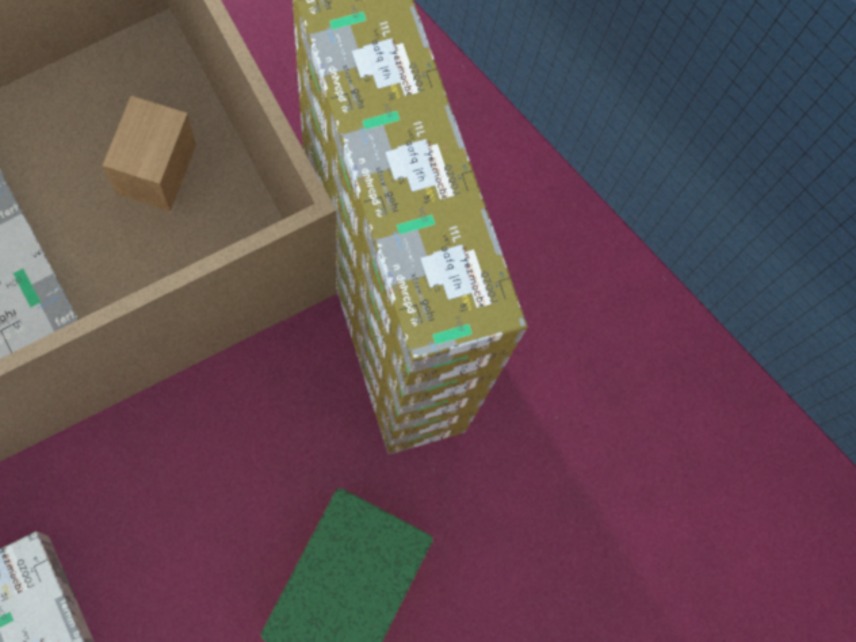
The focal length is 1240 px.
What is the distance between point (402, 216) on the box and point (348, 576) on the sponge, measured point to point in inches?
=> 11.5 inches
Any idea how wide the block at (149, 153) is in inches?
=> 2.2 inches
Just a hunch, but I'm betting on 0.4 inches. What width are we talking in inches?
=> 2.2 inches
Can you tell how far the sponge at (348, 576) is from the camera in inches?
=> 30.6 inches
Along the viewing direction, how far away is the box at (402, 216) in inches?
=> 22.6 inches
